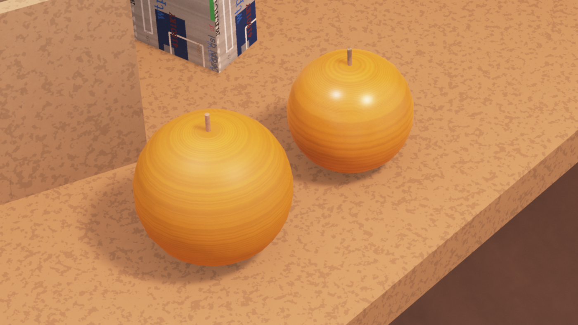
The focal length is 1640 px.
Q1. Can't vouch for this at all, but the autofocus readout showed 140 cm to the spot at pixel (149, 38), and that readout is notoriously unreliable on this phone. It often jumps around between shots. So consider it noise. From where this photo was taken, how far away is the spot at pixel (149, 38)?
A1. 98.2 cm.

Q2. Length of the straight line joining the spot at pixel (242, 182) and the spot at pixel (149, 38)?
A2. 21.6 cm.

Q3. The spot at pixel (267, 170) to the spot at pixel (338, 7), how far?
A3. 23.5 cm.

